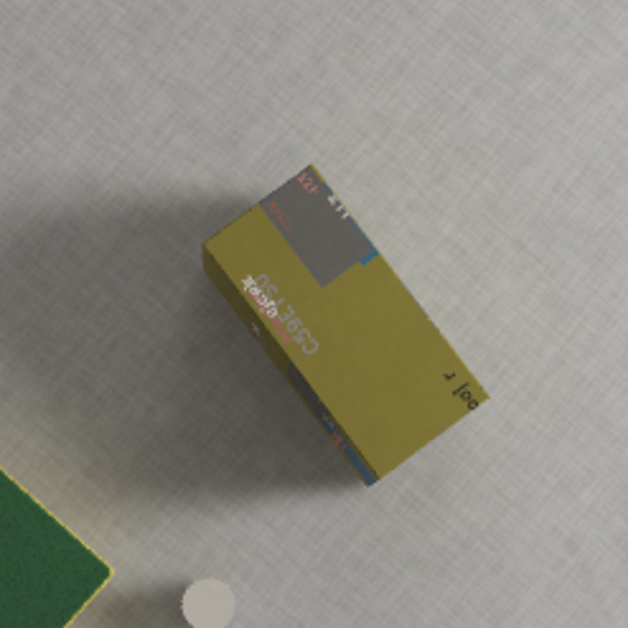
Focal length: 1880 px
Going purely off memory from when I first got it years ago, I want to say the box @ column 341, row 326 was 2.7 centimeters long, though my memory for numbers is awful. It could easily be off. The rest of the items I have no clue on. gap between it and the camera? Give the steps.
Physical size ~ 13.2 cm
Edge pixels: (251, 206), (428, 442)
Size in the image = sqrt((428 - 251)**2 + (442 - 206)**2) = 295 px
Depth = focal length * physical size / size in the image = 1880 * 13.2 / 295 = 84.1 cm
